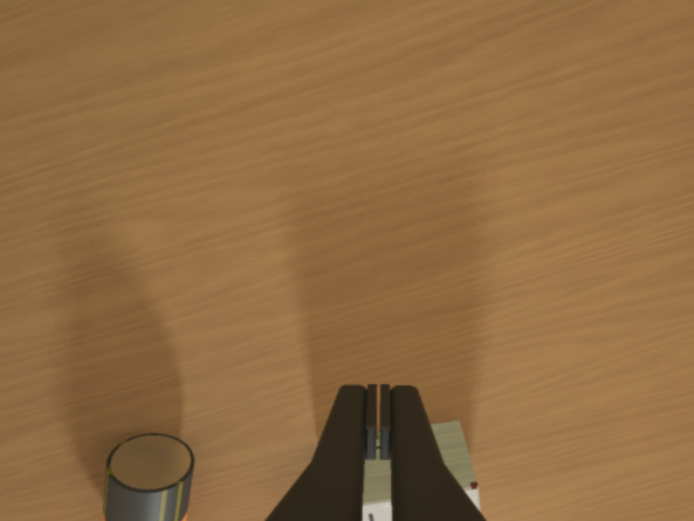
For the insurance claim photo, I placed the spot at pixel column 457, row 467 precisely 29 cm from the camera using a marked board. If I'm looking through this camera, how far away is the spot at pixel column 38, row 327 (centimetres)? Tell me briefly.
That's 29.8 cm.
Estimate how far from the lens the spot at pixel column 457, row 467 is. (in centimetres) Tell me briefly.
From what you told me, 29 cm.
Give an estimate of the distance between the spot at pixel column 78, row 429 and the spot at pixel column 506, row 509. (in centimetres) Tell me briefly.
It comes to 25.5 cm.
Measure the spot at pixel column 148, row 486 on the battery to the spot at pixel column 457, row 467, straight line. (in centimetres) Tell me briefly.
Straight line: 15.4 cm.
